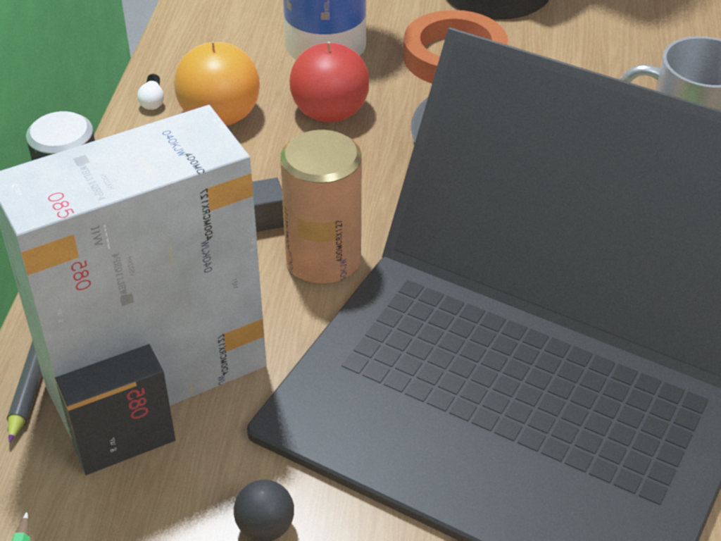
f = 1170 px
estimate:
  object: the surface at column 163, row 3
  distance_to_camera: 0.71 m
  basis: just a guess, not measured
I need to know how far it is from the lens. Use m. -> 1.333 m
